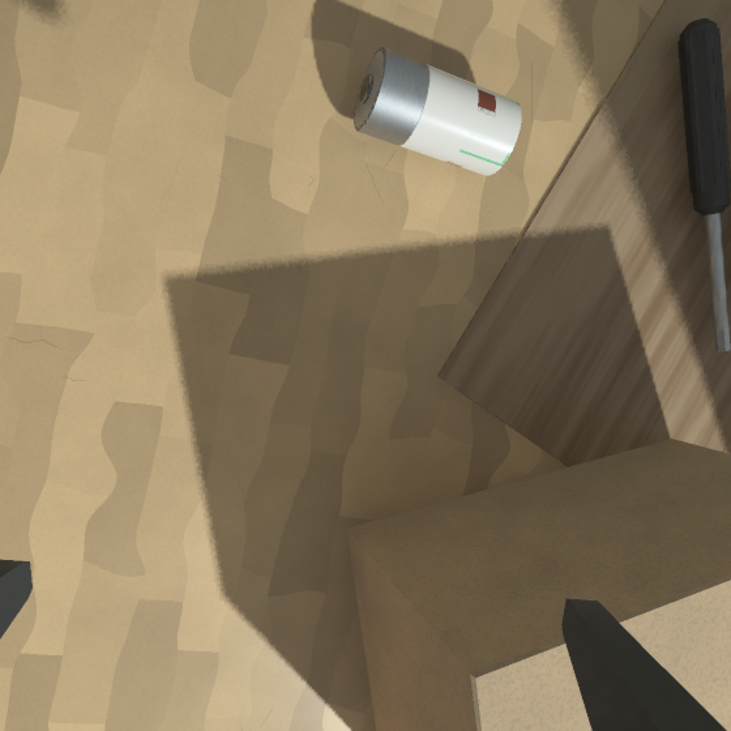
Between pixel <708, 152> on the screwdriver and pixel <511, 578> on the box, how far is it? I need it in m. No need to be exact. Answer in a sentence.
The direct distance between pixel <511, 578> on the box and pixel <708, 152> on the screwdriver works out to 0.19 m.
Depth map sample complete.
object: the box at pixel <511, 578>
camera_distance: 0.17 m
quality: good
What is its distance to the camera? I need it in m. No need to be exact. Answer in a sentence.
The camera is separated from the box at pixel <511, 578> by 0.17 m.
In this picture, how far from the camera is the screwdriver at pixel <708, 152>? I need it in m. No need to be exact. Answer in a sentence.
The z-distance from the camera to the screwdriver at pixel <708, 152> is 0.24 m.
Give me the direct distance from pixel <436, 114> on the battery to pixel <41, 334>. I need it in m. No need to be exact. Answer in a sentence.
Pixel <436, 114> on the battery and pixel <41, 334> are 0.14 m apart.
